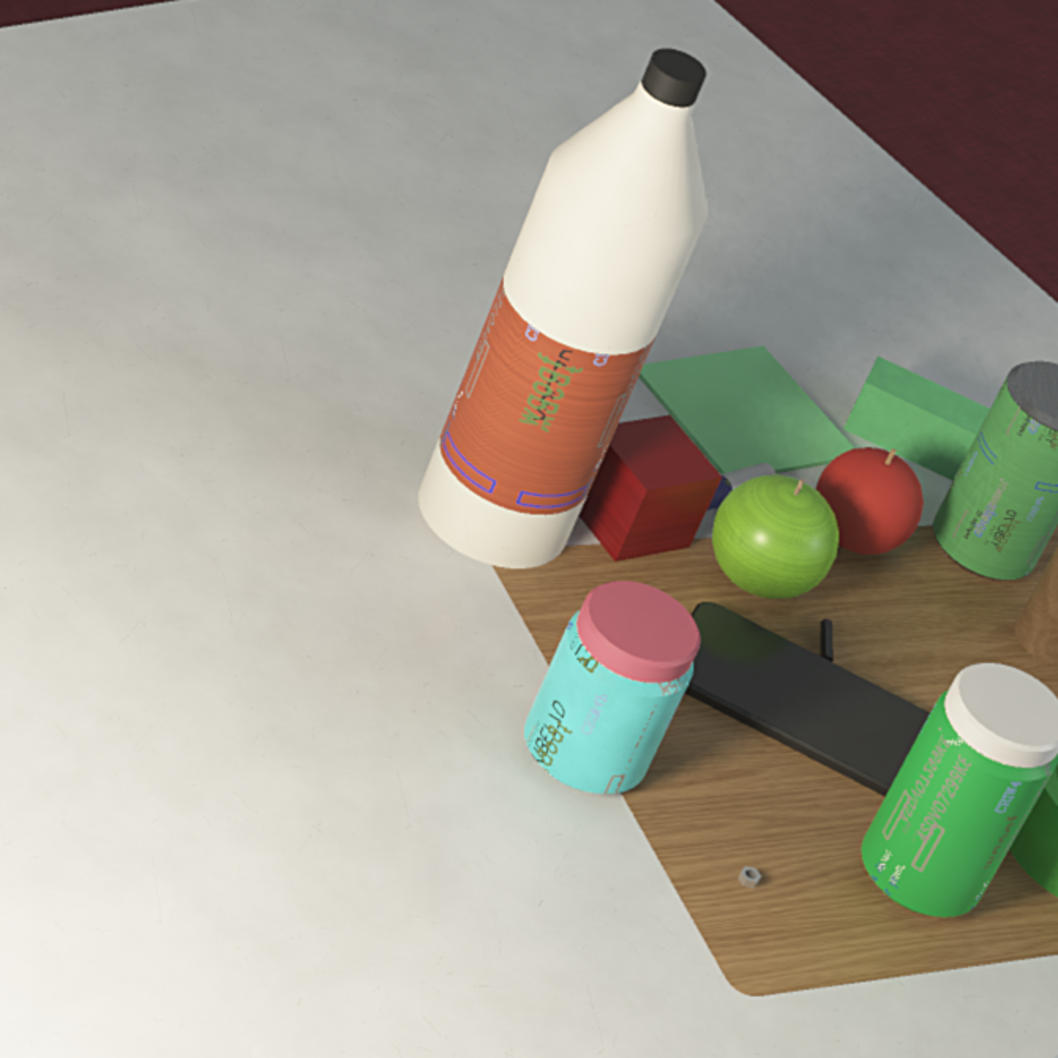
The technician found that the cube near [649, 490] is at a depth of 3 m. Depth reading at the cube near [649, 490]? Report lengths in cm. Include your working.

Distance = 300.0 cm (from the question)
There's nothing to calculate: the depth is 300.0 cm.
